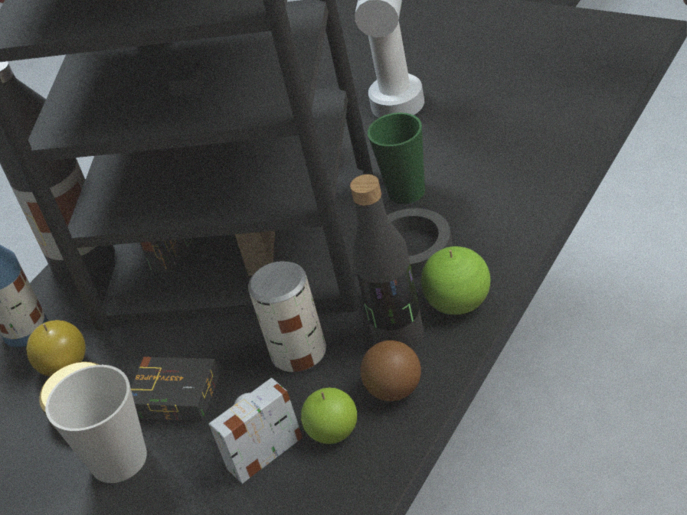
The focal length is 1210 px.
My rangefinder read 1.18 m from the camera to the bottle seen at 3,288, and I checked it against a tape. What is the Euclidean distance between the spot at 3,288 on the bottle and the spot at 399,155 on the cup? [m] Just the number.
0.41
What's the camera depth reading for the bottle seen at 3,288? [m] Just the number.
1.18
